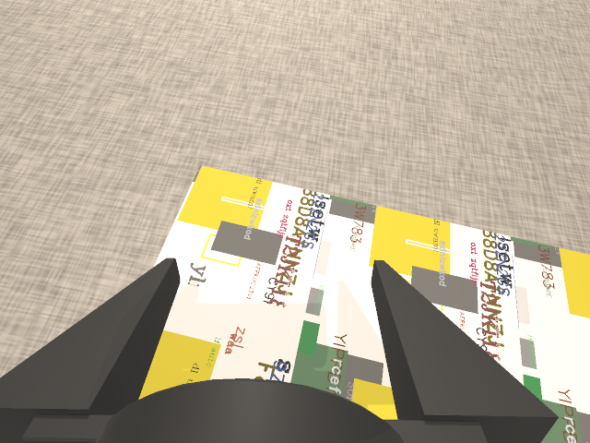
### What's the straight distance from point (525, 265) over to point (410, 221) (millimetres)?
77

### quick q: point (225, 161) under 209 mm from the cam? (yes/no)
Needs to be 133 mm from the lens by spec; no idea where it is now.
no

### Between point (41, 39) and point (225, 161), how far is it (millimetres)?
202

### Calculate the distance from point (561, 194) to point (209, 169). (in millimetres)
253

